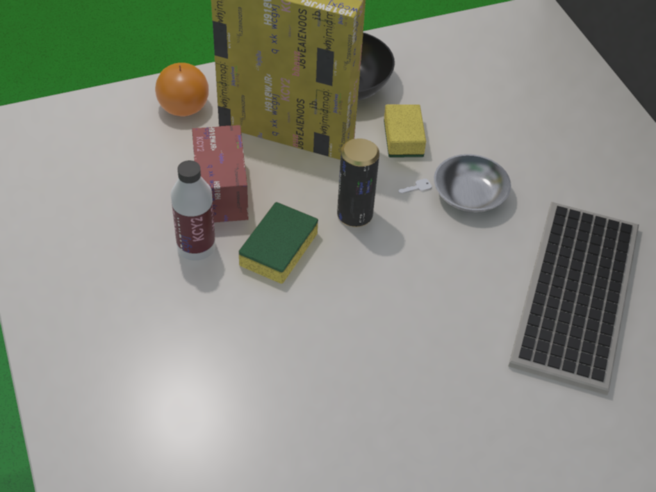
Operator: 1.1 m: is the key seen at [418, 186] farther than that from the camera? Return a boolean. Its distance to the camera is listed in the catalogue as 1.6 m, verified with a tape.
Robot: true
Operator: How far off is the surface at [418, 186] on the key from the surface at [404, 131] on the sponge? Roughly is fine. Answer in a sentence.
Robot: I get 0.1 m.
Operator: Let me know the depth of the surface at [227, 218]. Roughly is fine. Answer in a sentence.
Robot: It's 1.5 m away.
